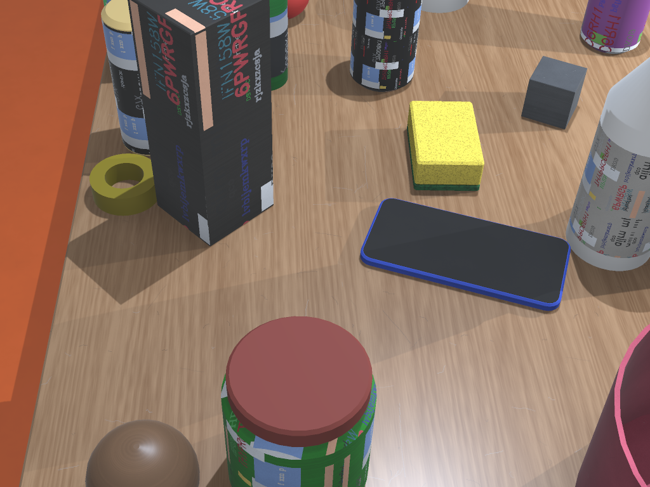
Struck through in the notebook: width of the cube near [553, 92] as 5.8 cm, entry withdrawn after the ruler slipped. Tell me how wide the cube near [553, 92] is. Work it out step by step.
Depth ≈ 82.0 cm
Edges: (528, 85), (578, 99)
Apparent span = √((578 − 528)² + (99 − 85)²) = 52 px
Focal length ≈ 900 px
Real span = depth × apparent span ÷ focal length = 82.0 × 52 ÷ 900 = 4.7 cm
